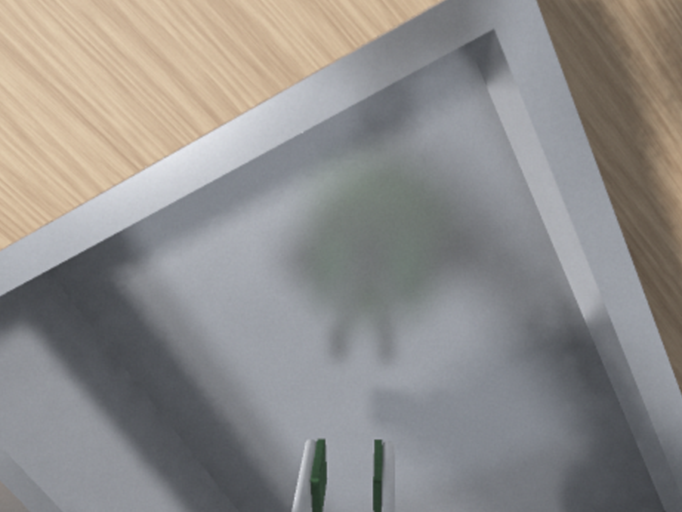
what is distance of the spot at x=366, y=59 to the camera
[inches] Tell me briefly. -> Depth: 4.1 in.
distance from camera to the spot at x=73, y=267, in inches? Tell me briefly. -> The camera is 7.3 in from the spot at x=73, y=267.
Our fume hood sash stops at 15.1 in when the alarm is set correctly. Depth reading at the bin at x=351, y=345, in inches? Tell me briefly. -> Maybe 7.3 in.
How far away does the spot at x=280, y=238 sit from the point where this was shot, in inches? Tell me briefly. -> Maybe 6.9 in.
